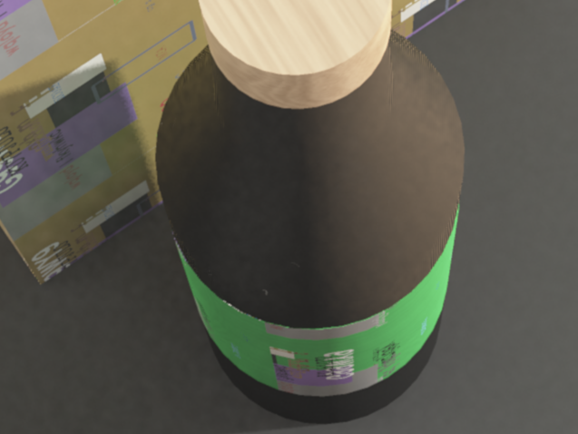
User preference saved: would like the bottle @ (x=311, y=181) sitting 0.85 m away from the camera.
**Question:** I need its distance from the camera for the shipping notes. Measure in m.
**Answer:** 0.395 m

